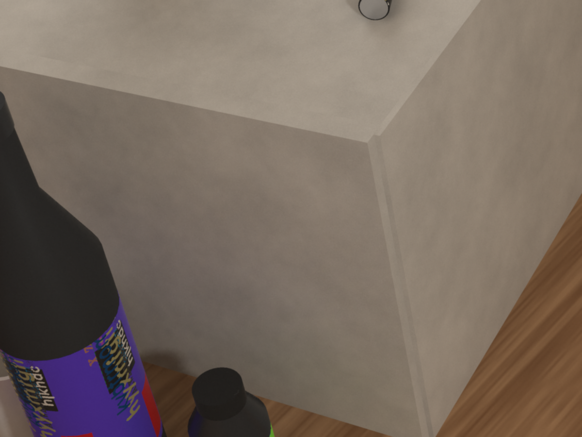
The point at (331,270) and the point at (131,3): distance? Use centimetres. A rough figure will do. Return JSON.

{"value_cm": 21}

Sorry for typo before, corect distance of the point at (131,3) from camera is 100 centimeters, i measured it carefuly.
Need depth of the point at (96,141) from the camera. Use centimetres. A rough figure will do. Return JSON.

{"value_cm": 97}

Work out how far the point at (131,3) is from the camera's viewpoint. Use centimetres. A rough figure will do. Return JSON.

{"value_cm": 100}

